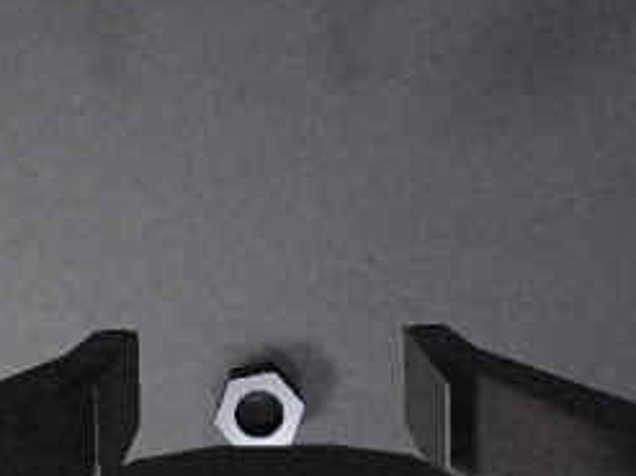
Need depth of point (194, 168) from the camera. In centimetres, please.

Depth: 25.4 cm.

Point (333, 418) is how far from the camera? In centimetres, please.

Maybe 27 cm.

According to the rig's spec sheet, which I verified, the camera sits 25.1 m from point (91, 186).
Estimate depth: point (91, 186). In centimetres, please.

That 25.1 m doesn't fit this picture. I'd estimate 25.1 cm.

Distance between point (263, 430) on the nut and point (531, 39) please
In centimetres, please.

I get 15.9 cm.

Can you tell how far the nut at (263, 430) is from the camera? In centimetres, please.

It's roughly 26 cm from the lens.

